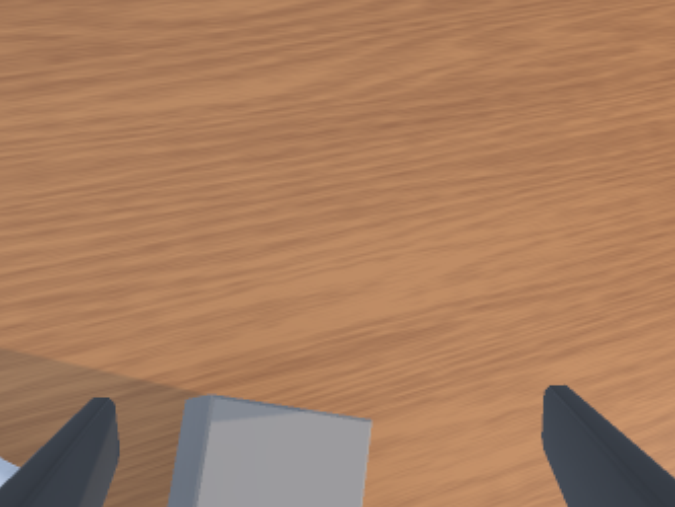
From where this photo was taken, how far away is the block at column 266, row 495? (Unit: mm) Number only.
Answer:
160
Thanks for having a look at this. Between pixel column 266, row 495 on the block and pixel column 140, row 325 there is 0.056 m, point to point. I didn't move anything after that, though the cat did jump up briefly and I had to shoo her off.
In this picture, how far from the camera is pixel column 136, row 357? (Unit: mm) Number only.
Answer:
192
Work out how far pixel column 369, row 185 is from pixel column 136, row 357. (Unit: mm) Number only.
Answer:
77
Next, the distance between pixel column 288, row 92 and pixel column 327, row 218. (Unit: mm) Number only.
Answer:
36
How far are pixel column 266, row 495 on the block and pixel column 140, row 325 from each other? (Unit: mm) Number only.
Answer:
56
